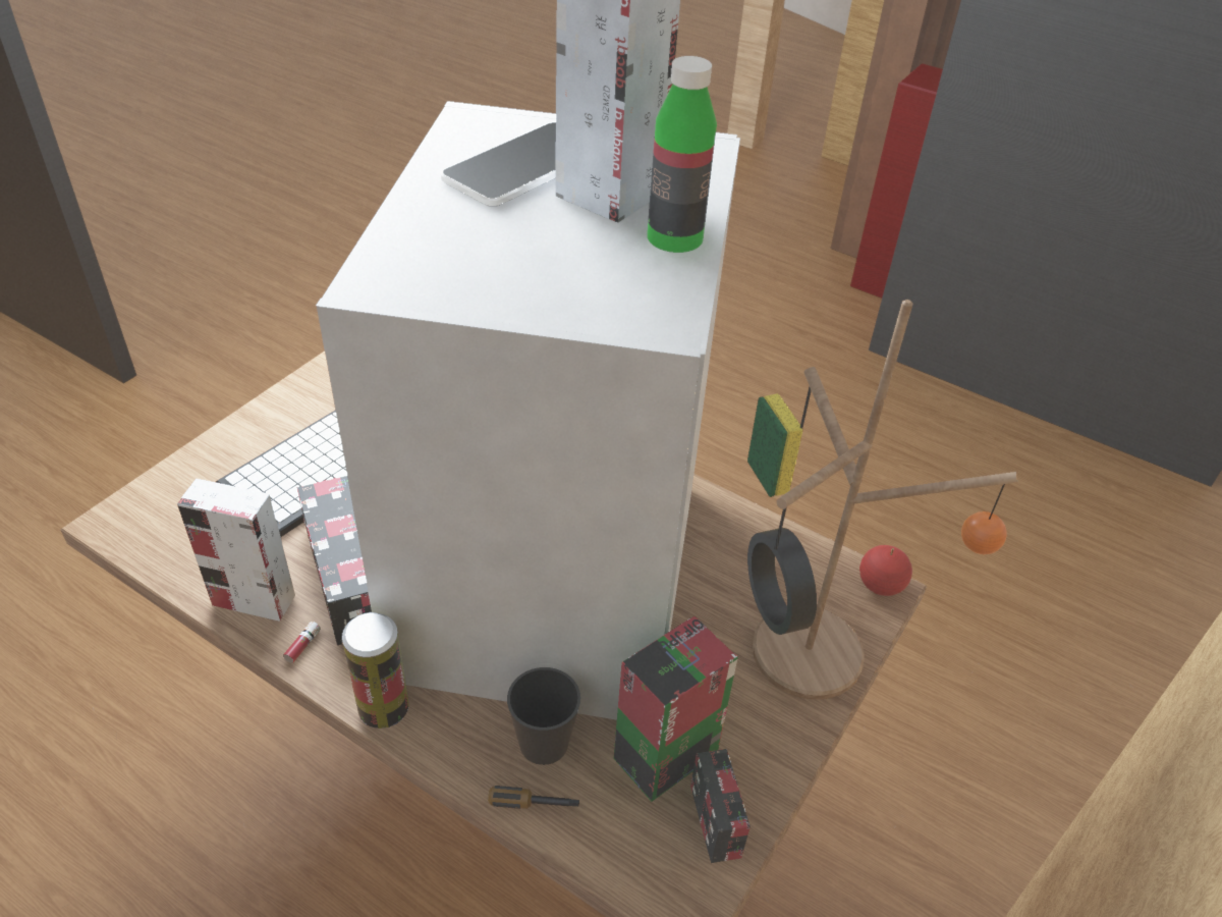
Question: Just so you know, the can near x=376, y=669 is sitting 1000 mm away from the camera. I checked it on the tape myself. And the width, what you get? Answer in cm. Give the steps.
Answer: Distance from the camera = 100.0 cm (your figure)
Endpoints: (350, 676), (402, 665)
Size in the image = √((402 - 350)² + (676 - 665)²) = 53 px
Focal length ≈ 1040 px
Physical size = distance from the camera · size in the image / focal length = 100.0 · 53 / 1040 = 5.1 cm
